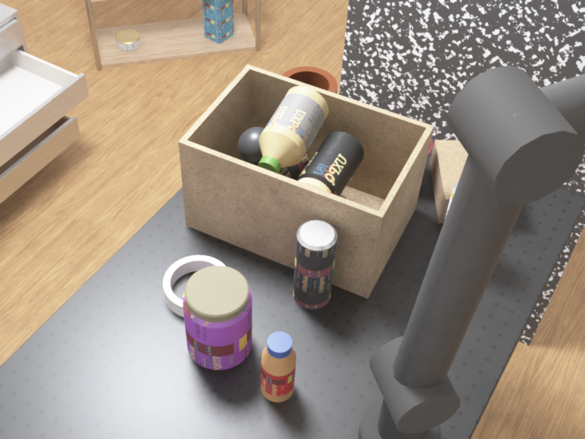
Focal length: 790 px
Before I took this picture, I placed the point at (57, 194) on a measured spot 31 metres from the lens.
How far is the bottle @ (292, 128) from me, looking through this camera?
1.087 metres
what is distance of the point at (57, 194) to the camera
Roughly 2.225 metres. The 31 metres figure must have the wrong number or unit.
